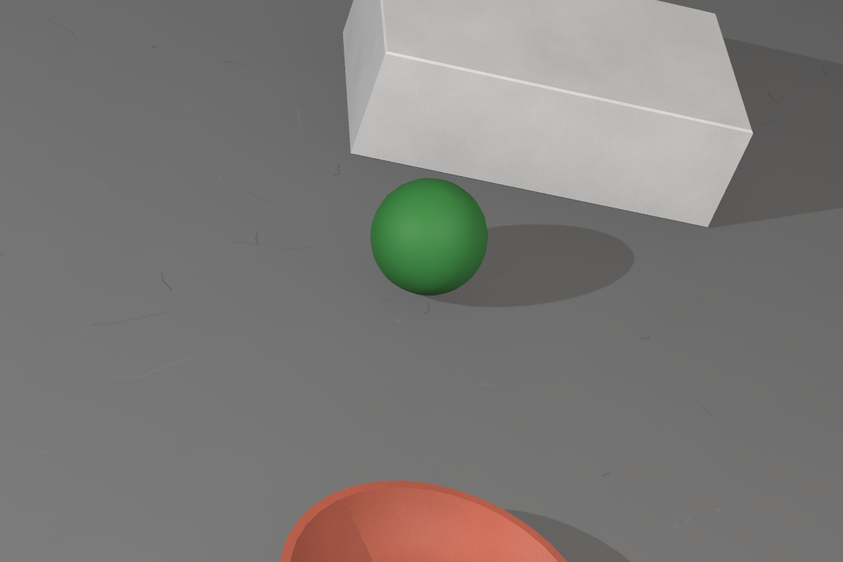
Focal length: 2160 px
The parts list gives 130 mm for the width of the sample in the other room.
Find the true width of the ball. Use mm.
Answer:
42
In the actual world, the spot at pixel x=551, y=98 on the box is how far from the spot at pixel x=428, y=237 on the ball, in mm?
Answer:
104
